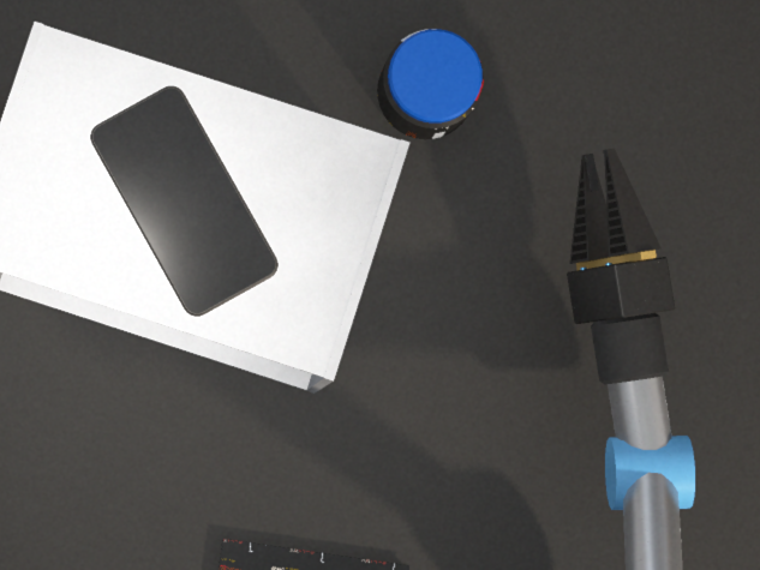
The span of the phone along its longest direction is 0.5 ft.
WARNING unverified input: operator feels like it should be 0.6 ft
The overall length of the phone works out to 0.5 ft.
